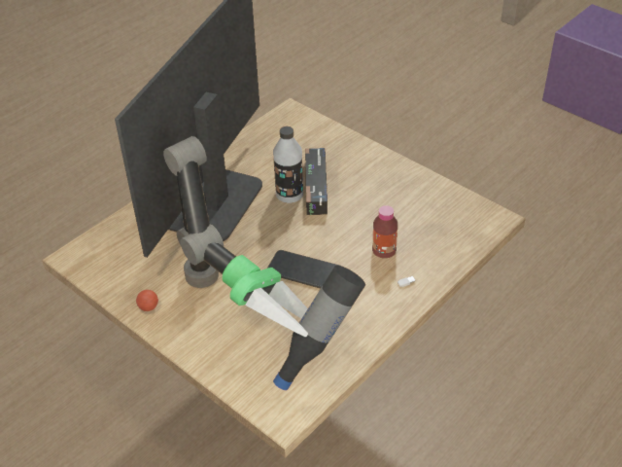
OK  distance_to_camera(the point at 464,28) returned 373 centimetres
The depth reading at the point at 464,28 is 373 centimetres.
